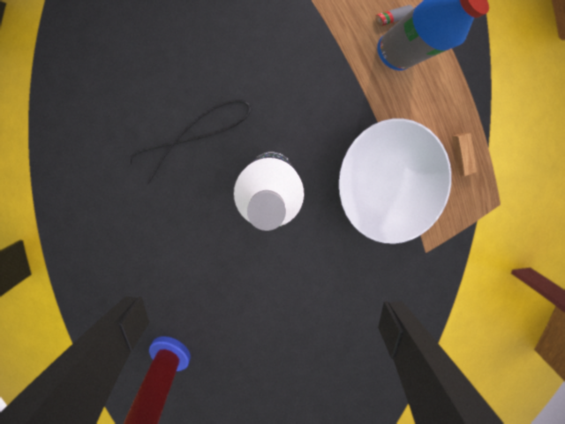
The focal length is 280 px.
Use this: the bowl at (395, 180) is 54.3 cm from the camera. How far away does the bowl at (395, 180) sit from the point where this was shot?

54.3 cm

